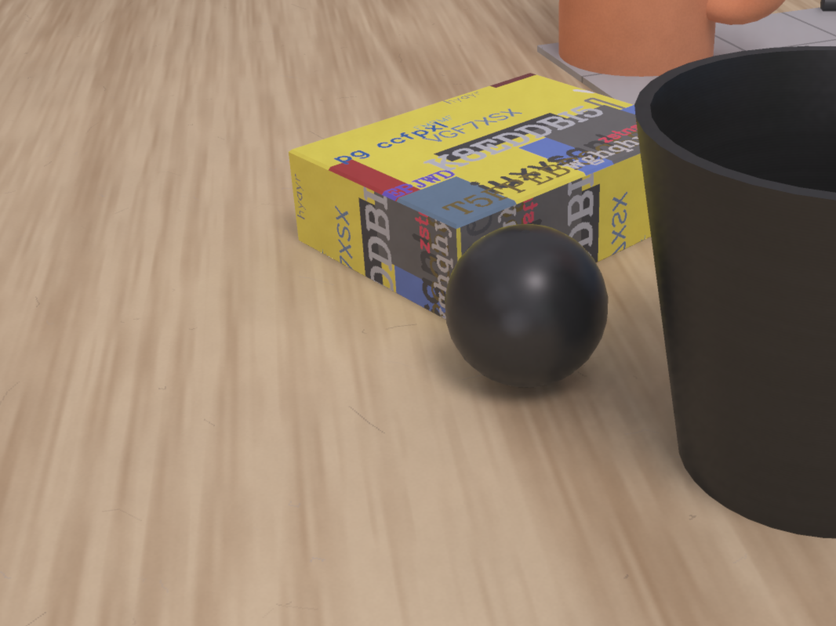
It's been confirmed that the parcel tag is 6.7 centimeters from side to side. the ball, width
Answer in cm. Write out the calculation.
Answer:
Distance from the camera ≈ 26.6 cm
Edge pixels: (468, 363), (583, 248)
Apparent span = √((583 - 468)² + (363 - 248)²) = 163 px
Focal length ≈ 1160 px
Real span = distance from the camera · apparent span / focal length = 26.6 · 163 / 1160 = 3.7 cm
